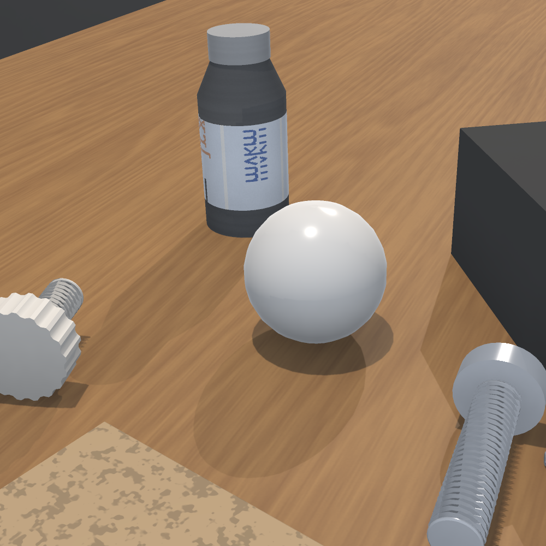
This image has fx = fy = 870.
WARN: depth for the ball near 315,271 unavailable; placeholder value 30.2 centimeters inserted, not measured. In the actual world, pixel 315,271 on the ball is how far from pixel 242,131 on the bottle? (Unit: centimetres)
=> 12.2
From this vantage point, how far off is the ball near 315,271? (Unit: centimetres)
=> 31.7
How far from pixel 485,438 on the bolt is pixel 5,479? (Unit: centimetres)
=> 15.5
